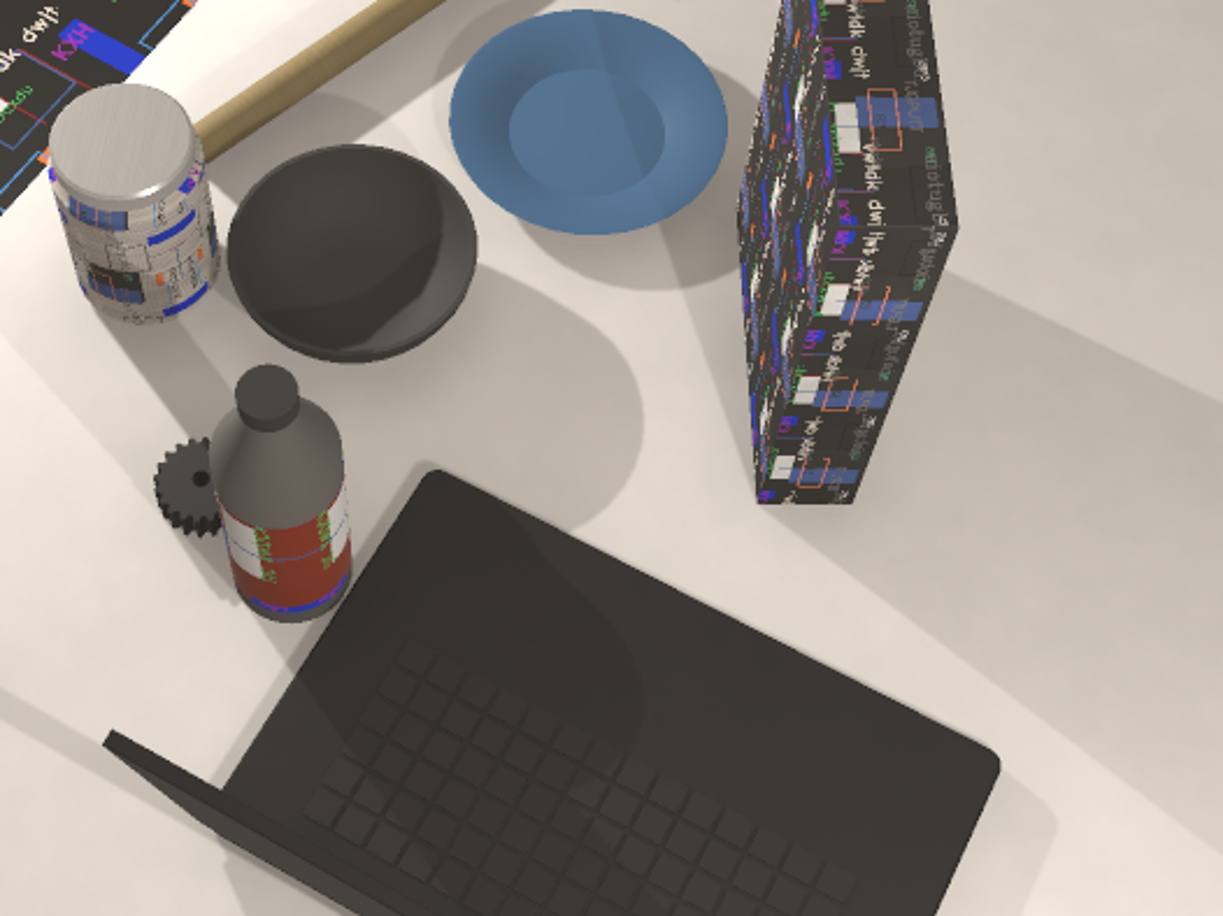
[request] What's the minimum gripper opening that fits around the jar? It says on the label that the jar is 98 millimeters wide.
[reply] 98 millimeters
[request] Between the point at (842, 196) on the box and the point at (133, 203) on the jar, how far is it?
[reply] It comes to 477 millimeters.
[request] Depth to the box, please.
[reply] 1143 millimeters from the camera.
